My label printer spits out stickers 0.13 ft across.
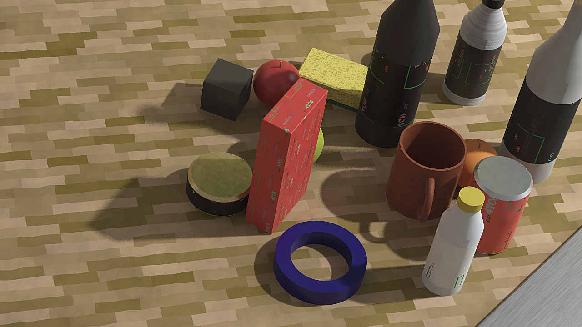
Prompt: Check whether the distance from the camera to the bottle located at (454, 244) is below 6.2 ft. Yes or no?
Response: Yes

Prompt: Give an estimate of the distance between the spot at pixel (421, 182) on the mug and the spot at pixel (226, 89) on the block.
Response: 0.9 ft

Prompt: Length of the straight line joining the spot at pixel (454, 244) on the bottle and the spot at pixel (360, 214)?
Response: 0.6 ft

